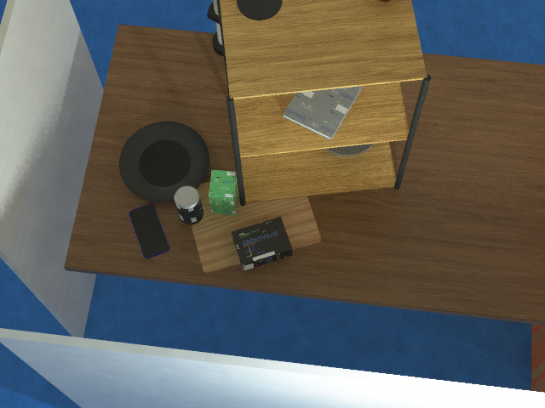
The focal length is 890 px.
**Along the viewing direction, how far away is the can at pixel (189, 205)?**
The can at pixel (189, 205) sits 230 cm from the camera.

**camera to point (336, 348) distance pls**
Relative to the camera, point (336, 348) sits at a depth of 313 cm.

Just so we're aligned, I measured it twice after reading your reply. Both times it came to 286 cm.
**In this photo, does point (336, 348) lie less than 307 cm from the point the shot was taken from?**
yep

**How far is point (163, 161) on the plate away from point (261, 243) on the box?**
Straight-line distance, point (163, 161) on the plate to point (261, 243) on the box: 35 cm.

